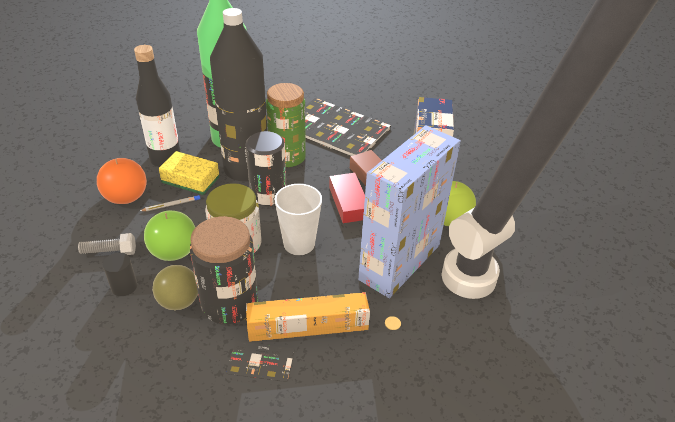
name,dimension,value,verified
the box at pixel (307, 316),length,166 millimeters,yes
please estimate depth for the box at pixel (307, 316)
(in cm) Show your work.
Actual size ~ 16.6 cm, as given
Opposite edges: (247, 322), (370, 311)
Size in the image = sqrt((370 - 247)**2 + (322 - 311)**2) = 123 px
Focal length ~ 600 px
Distance = focal length * actual size / size in the image = 600 * 16.6 / 123 = 81.0 cm
